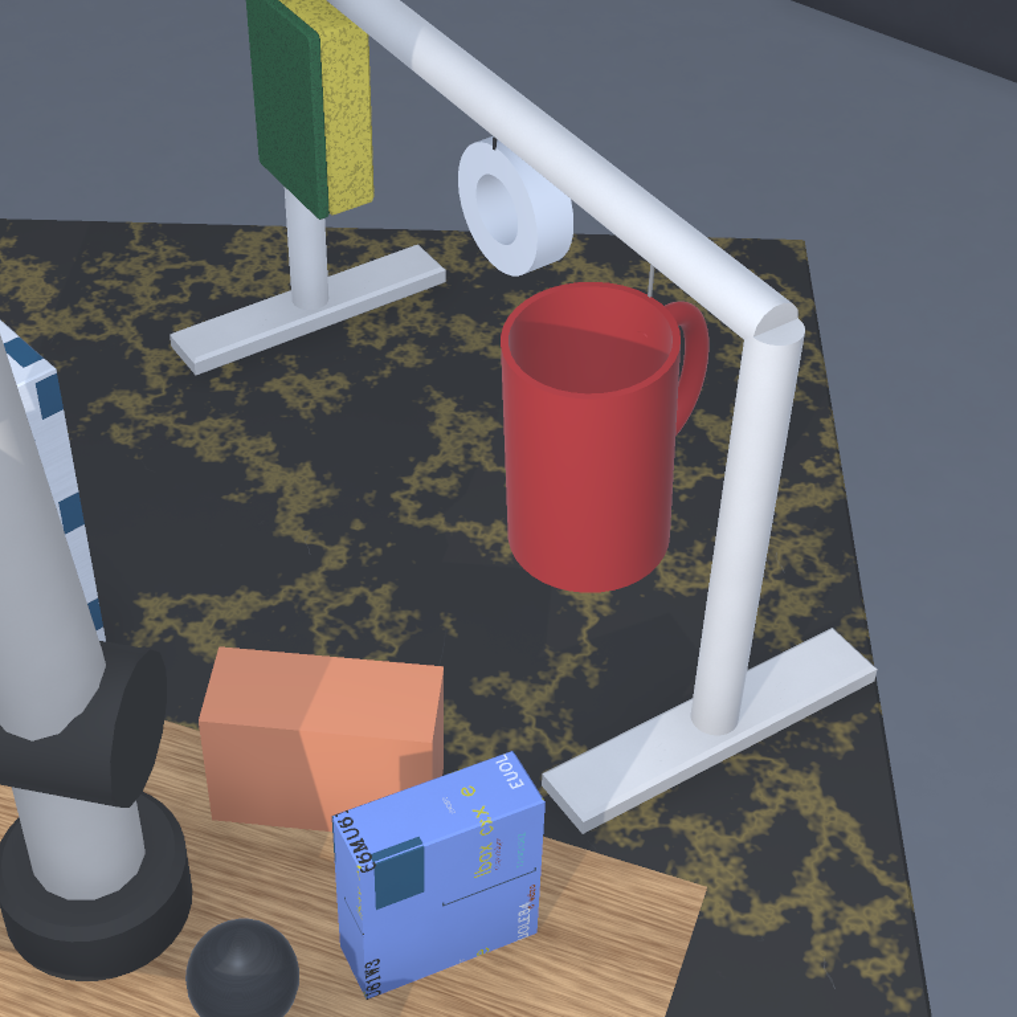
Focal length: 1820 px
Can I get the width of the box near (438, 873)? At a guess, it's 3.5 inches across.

3.2 inches

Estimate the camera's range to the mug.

27.1 inches

